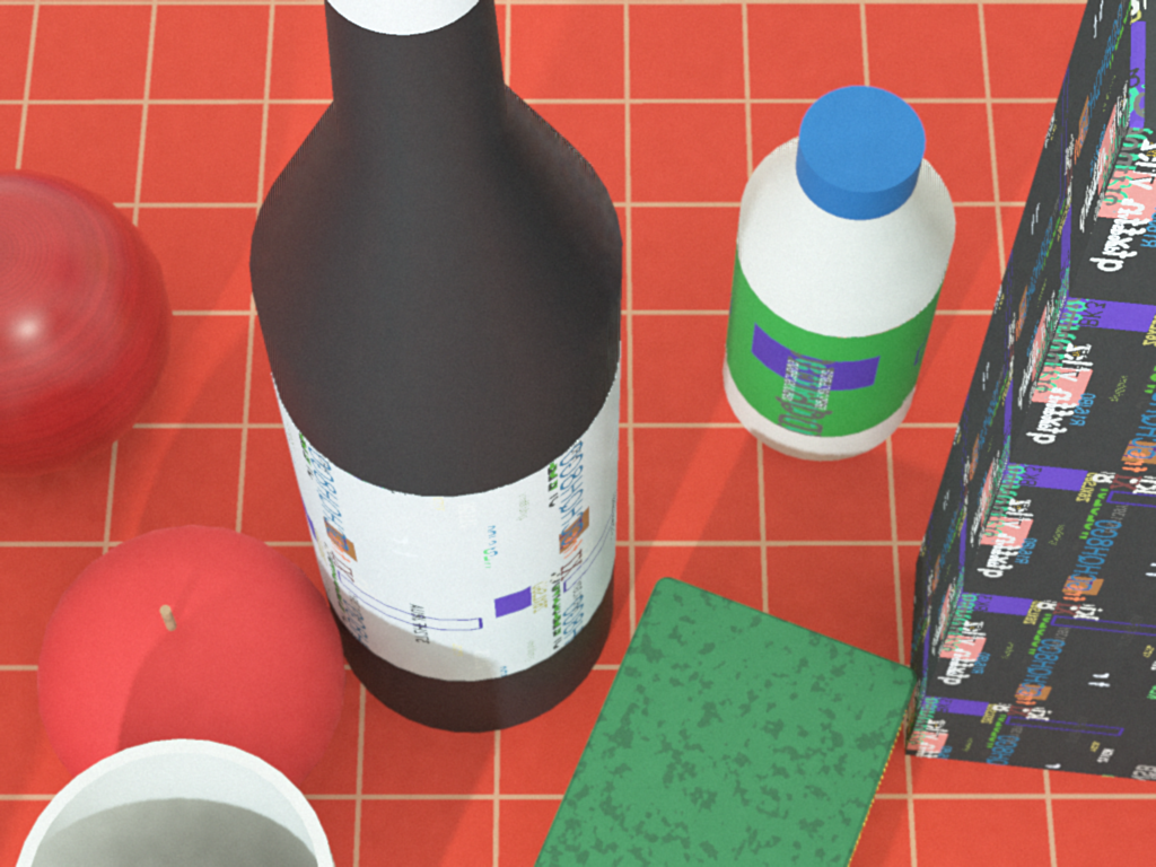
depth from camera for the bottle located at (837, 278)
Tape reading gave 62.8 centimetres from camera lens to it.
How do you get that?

Distance: about 62.8 cm (from the question)
No estimate is needed, so the answer is 62.8 cm.
